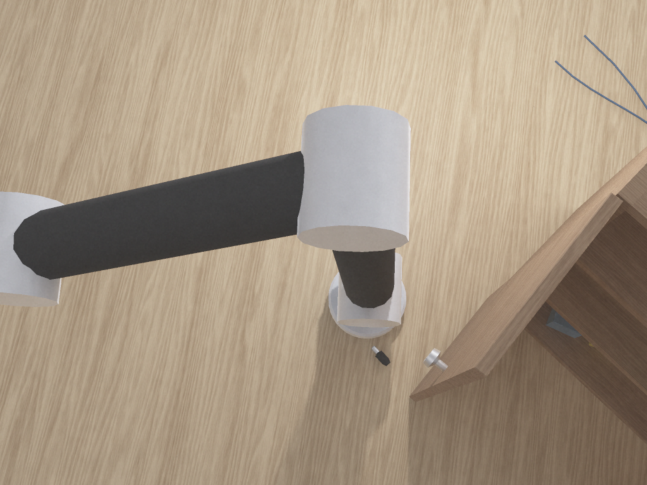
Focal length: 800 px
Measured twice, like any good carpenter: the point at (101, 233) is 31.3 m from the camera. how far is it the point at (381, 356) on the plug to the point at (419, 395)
Roughly 5.3 inches

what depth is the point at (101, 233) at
It looks closer to 31.3 inches, so I'd double-check that 31.3 m.

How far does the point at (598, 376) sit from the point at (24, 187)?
Roughly 41.1 inches

